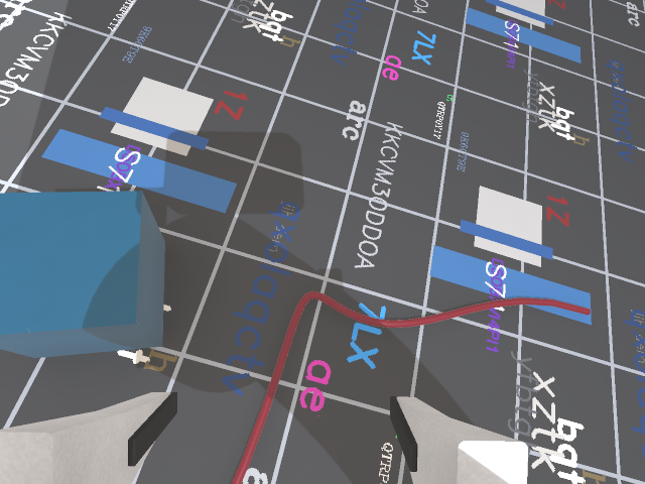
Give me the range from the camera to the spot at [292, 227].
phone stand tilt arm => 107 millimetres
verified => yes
212 millimetres
